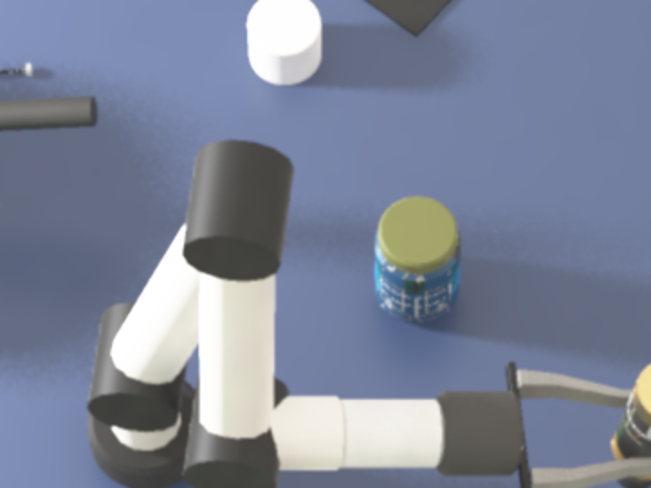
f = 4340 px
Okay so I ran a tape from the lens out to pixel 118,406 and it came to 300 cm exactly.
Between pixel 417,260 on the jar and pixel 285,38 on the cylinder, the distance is 23 cm.
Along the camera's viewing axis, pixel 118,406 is 300 cm out.
